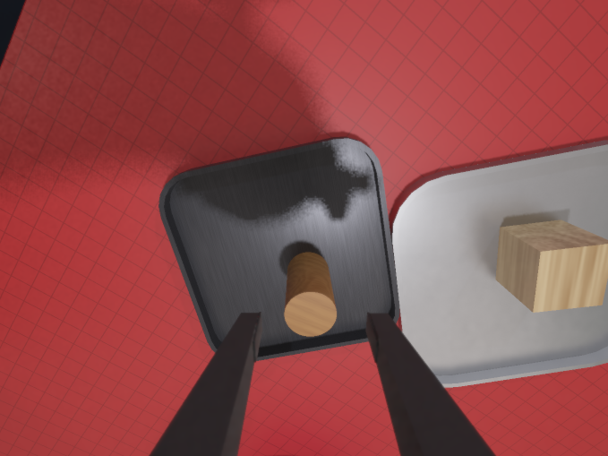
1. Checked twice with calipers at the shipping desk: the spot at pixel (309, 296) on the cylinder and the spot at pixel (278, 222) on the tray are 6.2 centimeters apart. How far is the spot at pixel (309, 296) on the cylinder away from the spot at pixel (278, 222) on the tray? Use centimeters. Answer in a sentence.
Measured in 3D, the distance from the spot at pixel (309, 296) on the cylinder to the spot at pixel (278, 222) on the tray is 6.2 centimeters.
